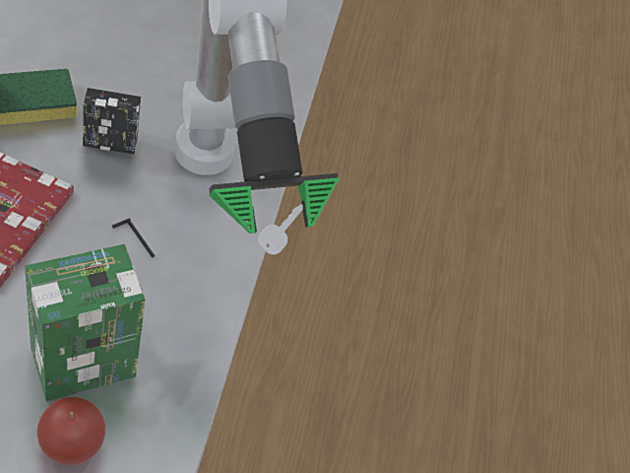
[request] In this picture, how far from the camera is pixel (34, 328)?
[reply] ~36.5in
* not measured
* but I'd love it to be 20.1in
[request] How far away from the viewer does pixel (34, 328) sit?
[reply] ~36.5in
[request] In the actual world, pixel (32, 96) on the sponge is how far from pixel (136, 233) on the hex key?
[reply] ~9.7in
